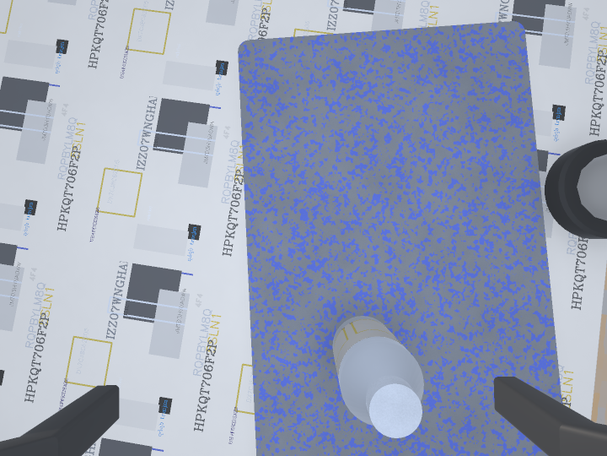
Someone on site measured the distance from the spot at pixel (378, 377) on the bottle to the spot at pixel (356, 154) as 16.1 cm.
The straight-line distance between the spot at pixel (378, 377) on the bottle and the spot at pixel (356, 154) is 16.1 cm.
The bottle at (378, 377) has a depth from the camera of 16.7 cm.
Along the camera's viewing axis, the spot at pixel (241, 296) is 26 cm out.
